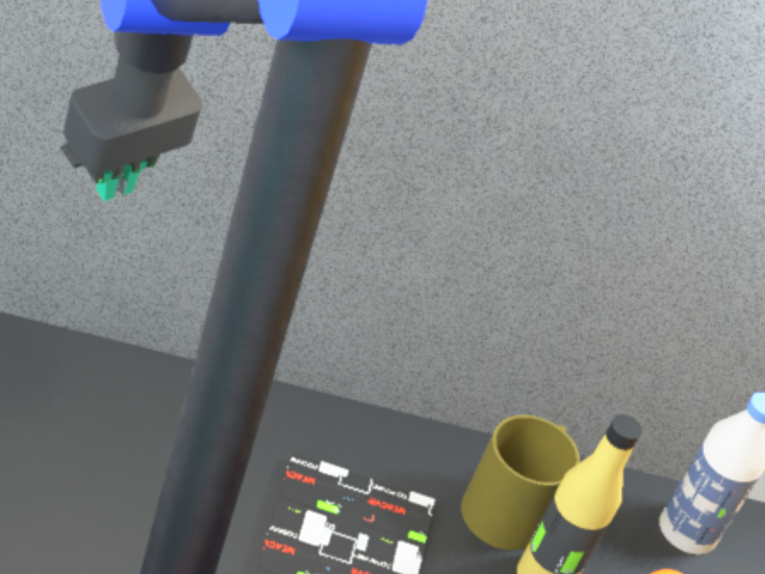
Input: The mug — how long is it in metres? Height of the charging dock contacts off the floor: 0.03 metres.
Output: ~0.14 metres
